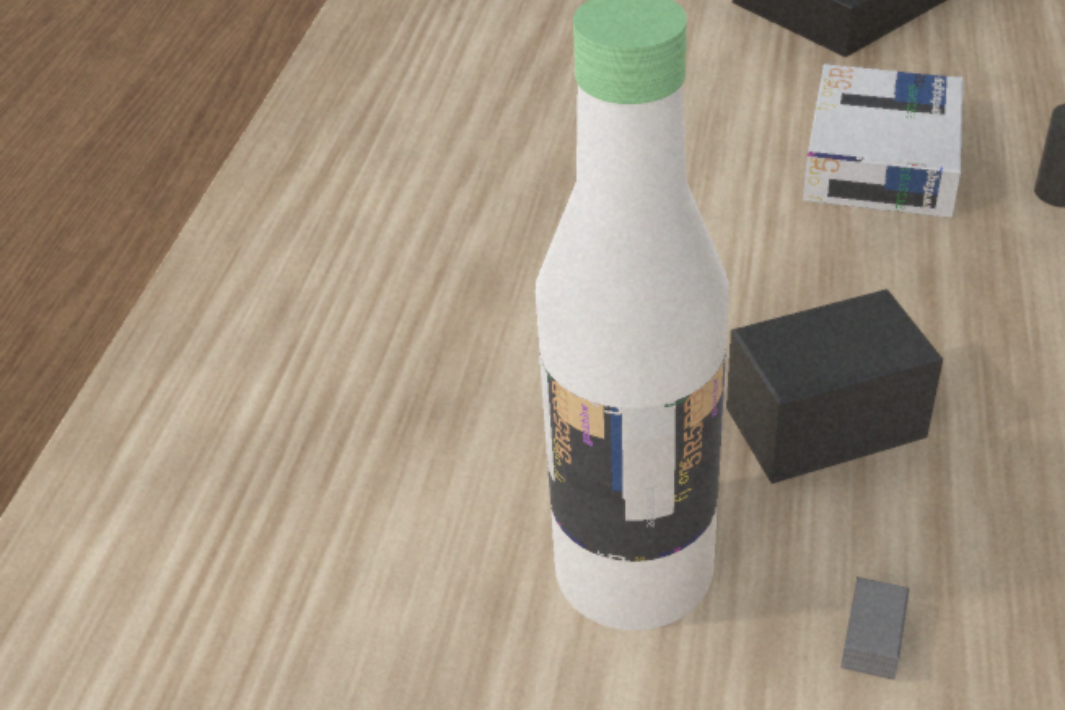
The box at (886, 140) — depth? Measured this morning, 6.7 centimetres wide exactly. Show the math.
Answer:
Real size = 6.7 cm, as given
Opposite edges: (811, 131), (960, 148)
Size in the image = sqrt((960 - 811)^2 + (148 - 131)^2) = 150 px
Focal length: about 1330 px
Depth = focal length * real size / size in the image = 1330 * 6.7 / 150 = 59.4 cm
